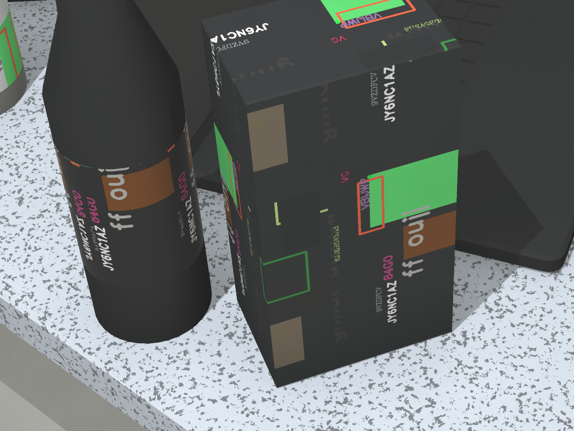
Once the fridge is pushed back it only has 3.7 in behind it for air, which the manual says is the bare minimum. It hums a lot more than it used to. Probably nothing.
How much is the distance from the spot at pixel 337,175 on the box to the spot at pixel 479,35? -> 11 in
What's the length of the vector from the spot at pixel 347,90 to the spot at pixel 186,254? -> 5.7 in
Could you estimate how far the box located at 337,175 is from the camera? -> 21.6 in
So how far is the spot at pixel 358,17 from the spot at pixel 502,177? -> 7.6 in
